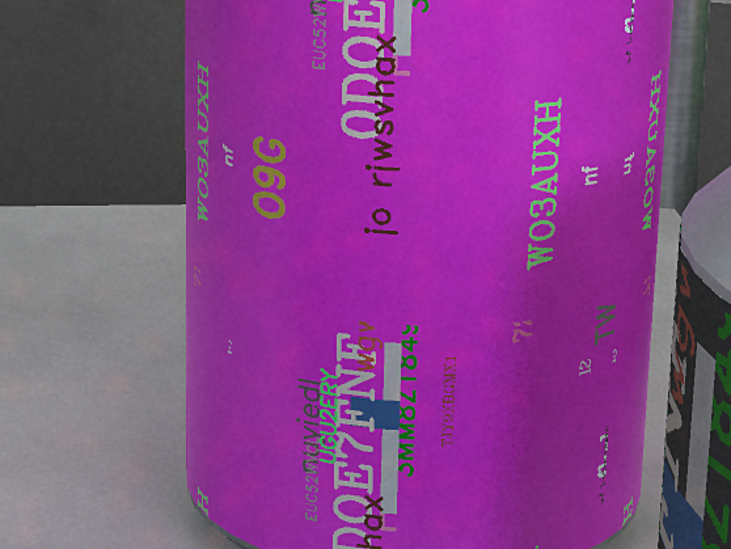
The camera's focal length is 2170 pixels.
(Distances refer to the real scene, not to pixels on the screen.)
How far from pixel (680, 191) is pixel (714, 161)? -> approx 0.079 meters
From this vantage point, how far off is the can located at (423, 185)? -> Approximately 0.303 meters.
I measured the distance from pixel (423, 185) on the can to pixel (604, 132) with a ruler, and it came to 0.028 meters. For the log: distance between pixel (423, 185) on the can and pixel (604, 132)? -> 0.028 meters
